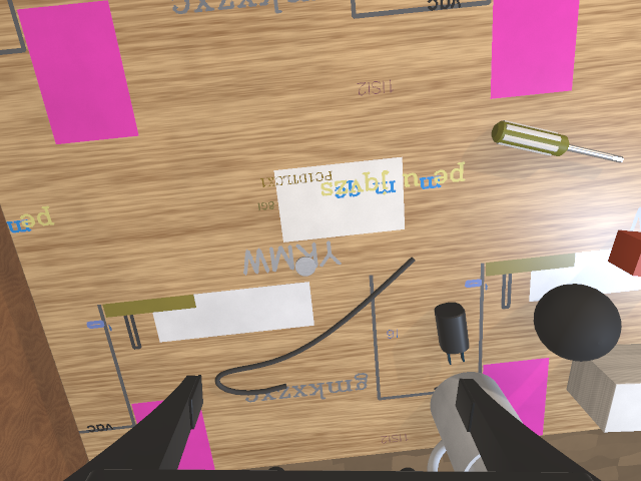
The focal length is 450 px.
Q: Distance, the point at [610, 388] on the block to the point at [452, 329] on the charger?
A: Around 14.5 cm
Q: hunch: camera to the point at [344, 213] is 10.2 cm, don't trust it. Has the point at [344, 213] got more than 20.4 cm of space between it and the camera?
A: Yes
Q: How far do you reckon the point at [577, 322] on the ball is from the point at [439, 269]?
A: Around 11.7 cm
